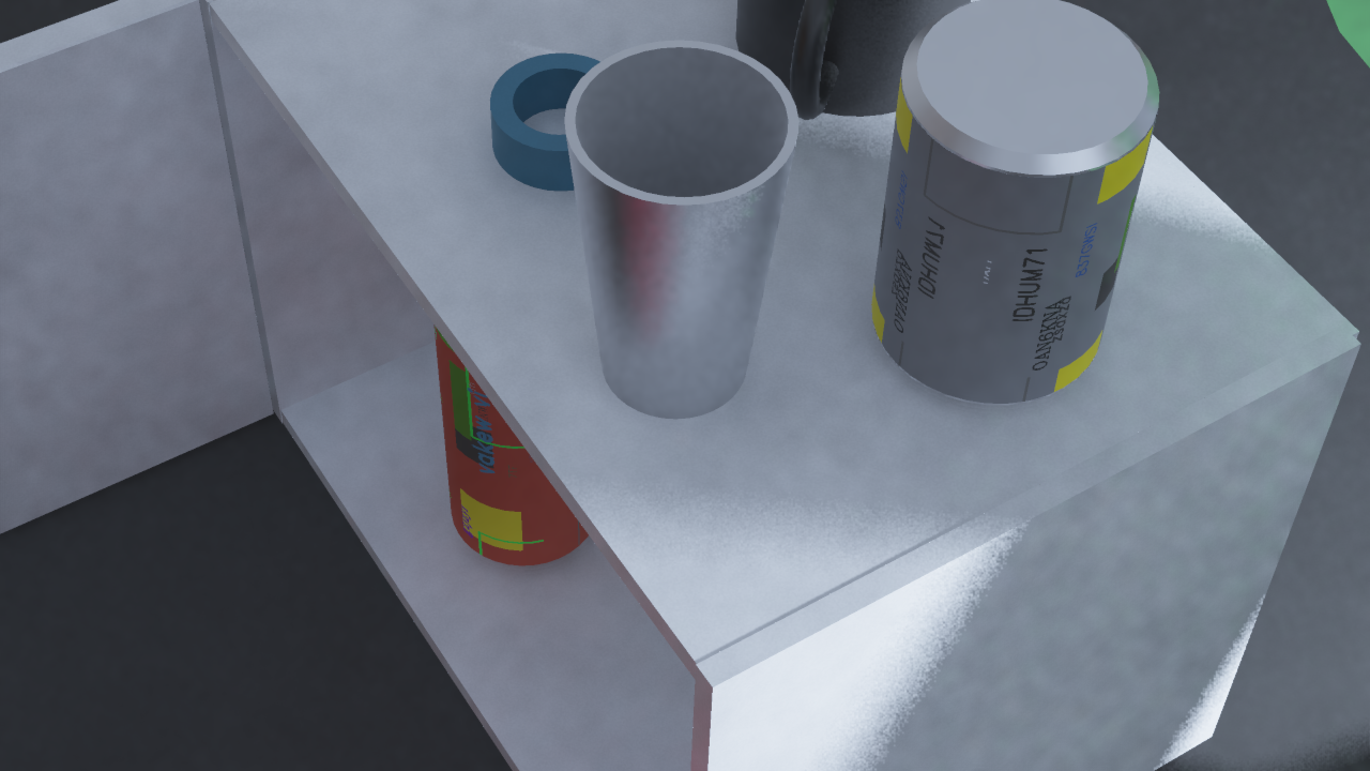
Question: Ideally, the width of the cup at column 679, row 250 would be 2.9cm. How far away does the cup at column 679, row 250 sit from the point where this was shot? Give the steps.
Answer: Actual span: about 5.8 cm
Edges: (582, 243), (780, 213)
Span in the image = sqrt((780 - 582)^2 + (243 - 213)^2) = 200 px
Focal length: about 2350 px
Depth = focal length * actual span / span in the image = 2350 * 5.8 / 200 = 68.2 cm
